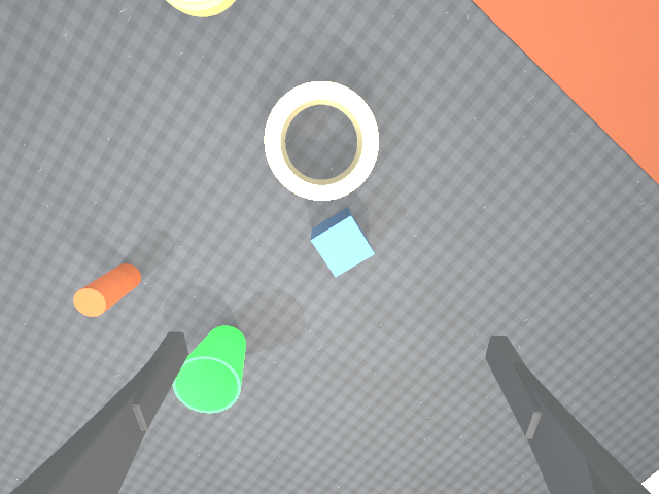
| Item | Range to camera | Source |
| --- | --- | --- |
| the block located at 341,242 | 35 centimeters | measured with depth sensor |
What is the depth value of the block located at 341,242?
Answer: 35 centimeters
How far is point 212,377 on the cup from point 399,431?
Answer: Around 26 centimeters
